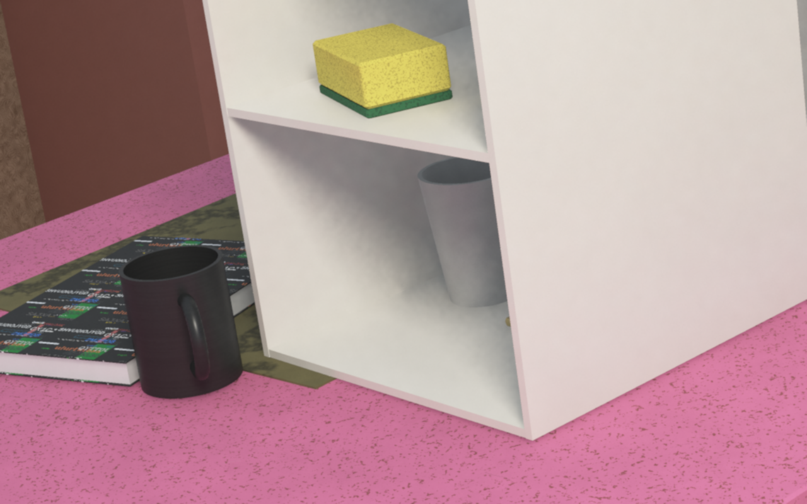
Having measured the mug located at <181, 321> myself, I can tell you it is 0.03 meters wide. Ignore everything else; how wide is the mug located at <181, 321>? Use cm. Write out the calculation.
True span ≈ 3.0 cm (your figure)
No estimate is needed, so the answer is 3.0 cm.
